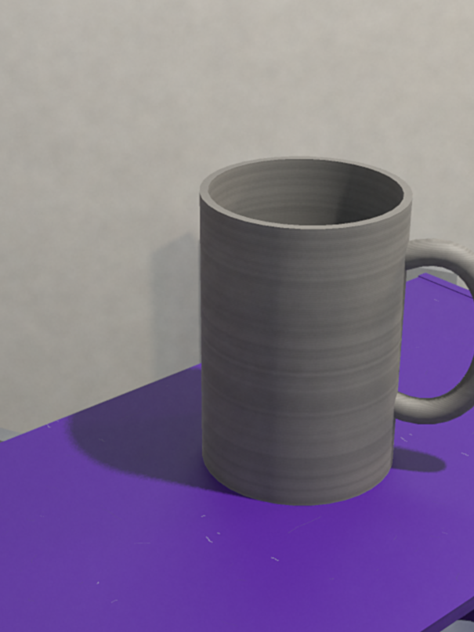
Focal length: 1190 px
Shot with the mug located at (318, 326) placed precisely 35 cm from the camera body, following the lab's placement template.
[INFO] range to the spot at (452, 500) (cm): 38
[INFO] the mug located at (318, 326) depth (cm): 35
